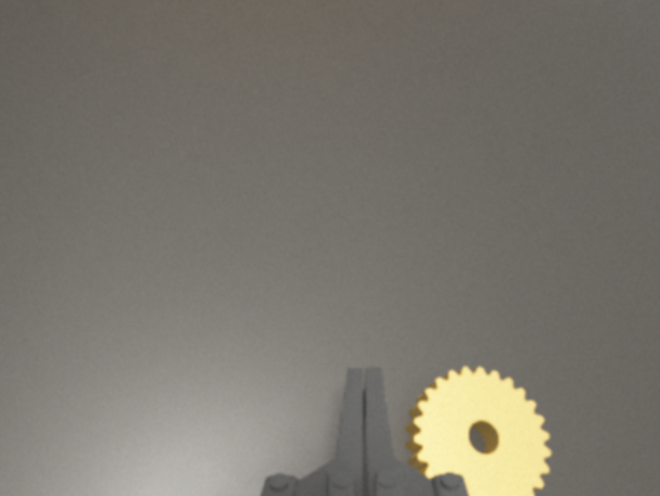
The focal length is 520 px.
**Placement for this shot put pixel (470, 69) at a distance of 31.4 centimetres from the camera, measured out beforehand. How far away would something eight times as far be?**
251.2 centimetres

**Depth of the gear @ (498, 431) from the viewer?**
19.1 centimetres

